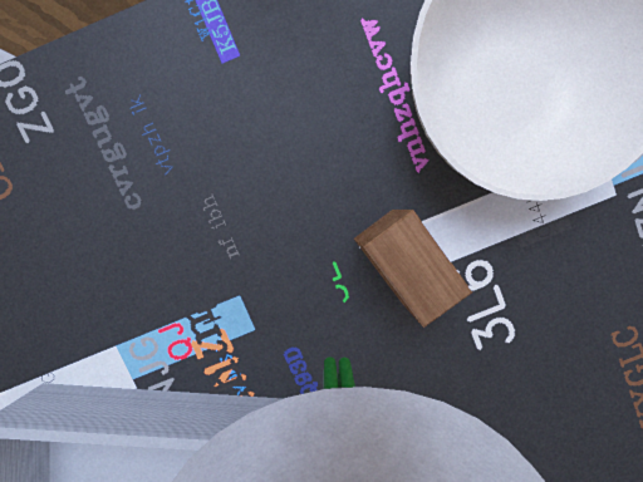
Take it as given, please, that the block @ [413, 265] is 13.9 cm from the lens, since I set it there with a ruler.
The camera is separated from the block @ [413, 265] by 13.9 cm.
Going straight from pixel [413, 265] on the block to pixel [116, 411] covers 16.6 cm.
